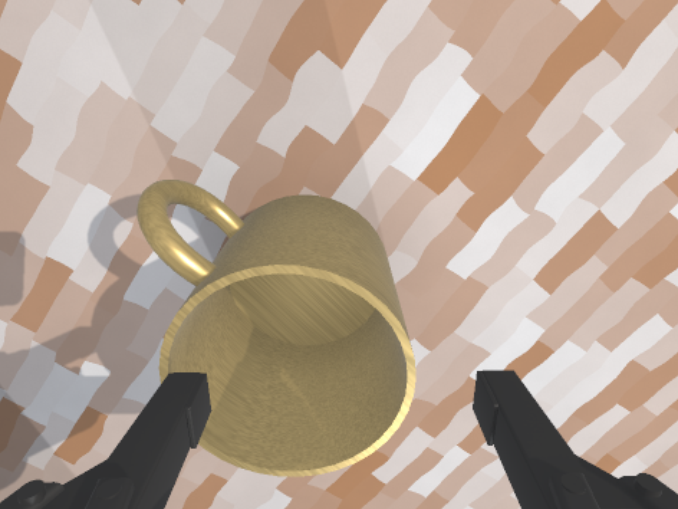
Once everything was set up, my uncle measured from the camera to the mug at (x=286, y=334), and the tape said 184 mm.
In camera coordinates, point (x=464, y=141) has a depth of 158 mm.
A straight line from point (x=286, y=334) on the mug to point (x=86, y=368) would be 90 mm long.
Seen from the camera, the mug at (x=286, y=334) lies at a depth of 184 mm.
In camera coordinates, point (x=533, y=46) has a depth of 146 mm.
